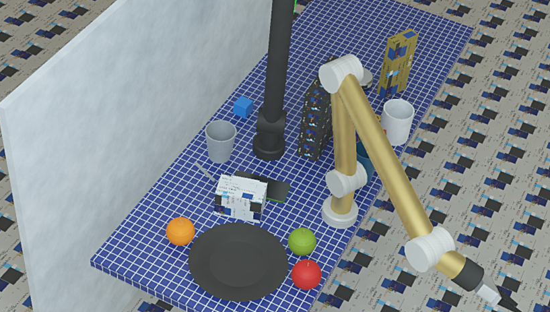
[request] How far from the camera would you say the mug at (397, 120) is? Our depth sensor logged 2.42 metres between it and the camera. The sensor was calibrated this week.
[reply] Depth: 2.42 metres.
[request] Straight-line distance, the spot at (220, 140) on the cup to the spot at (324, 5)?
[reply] It comes to 0.75 metres.
